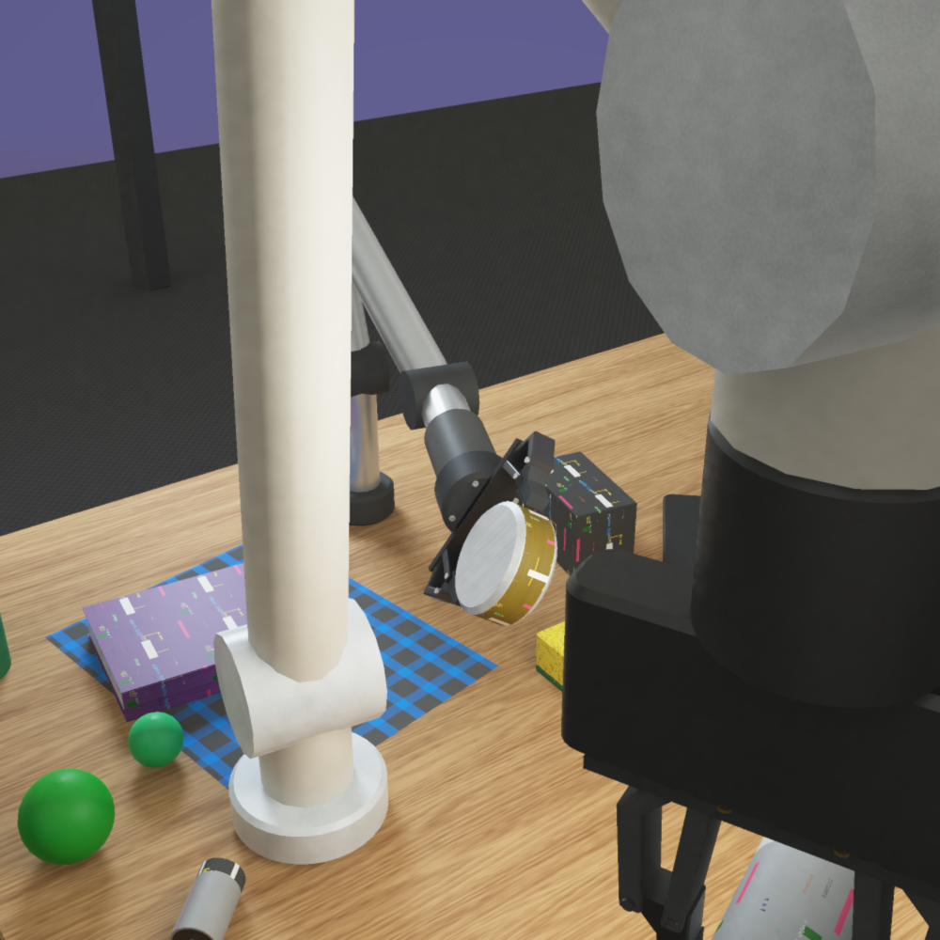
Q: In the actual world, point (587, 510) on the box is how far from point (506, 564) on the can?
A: 35 centimeters.
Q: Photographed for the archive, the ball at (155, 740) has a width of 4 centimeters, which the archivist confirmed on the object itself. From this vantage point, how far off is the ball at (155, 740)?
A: 91 centimeters.
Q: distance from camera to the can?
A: 81 centimeters.
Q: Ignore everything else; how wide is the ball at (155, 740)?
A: 4 centimeters.
